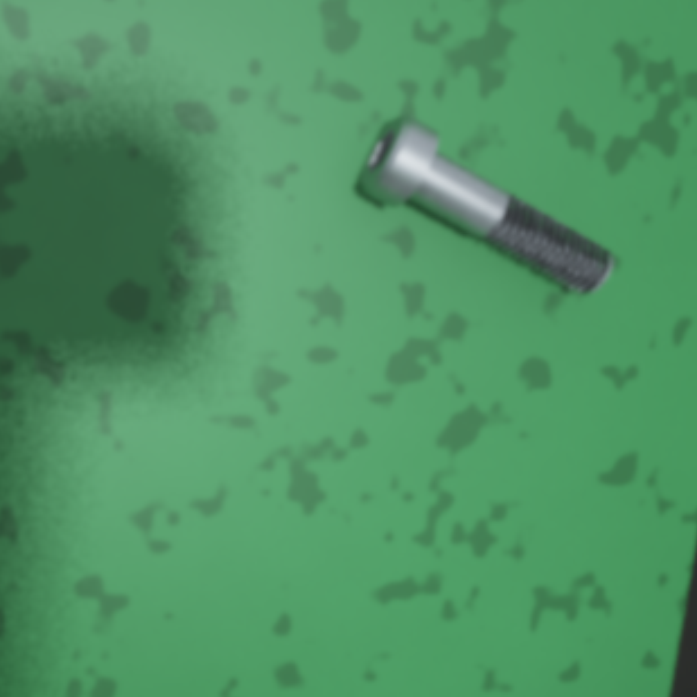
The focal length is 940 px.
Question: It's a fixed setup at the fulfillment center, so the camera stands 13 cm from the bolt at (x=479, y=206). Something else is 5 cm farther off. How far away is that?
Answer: 18 cm

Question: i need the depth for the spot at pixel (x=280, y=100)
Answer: About 13 cm

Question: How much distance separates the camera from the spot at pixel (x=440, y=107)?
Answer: About 13.7 cm

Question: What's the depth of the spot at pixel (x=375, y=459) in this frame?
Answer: About 14 cm

